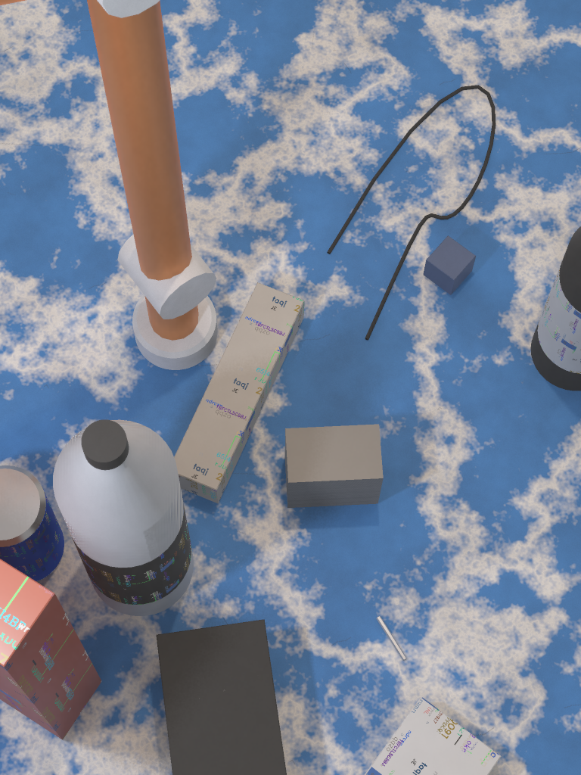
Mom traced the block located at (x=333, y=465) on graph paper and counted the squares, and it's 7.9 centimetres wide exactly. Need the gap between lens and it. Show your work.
Physical size: about 7.9 cm (given)
Edges: (285, 468), (381, 463)
Size in pixels = sqrt((381 - 285)^2 + (468 - 463)^2) = 96 px
Focal length: about 1560 px
Distance = focal length * physical size / size in pixels = 1560 * 7.9 / 96 = 128.4 cm
